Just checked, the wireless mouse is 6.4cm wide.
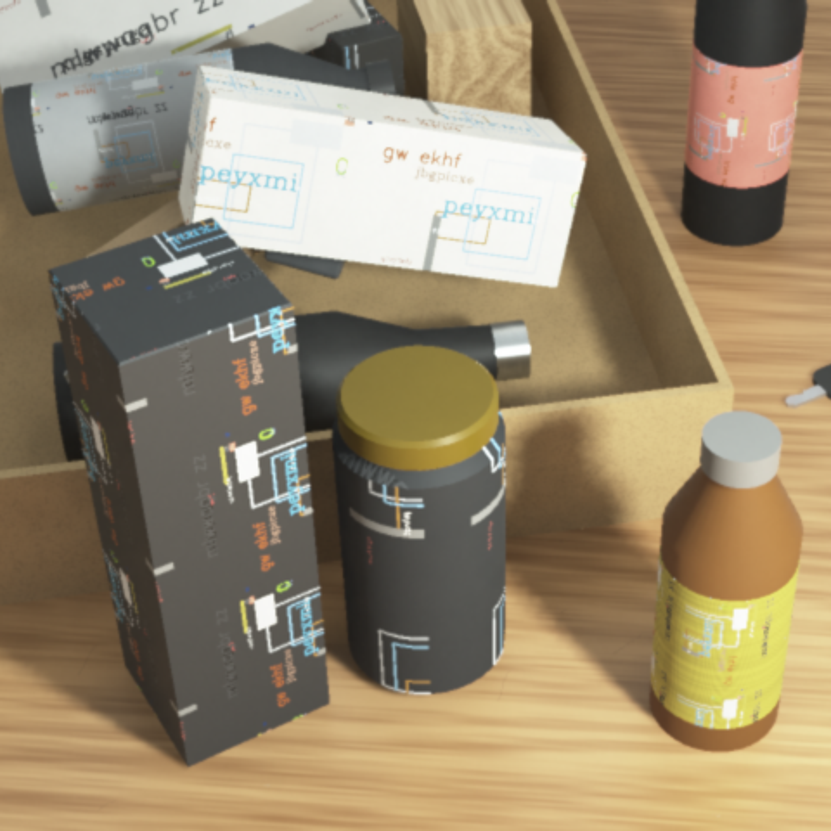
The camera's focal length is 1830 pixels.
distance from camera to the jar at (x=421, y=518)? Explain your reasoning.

True size: about 6.7 cm
Endpoints: (340, 520), (504, 520)
Size in the image = 504 - 340 = 164 px
Distance = focal length * true size / size in the image = 1830 * 6.7 / 164 = 74.8 cm
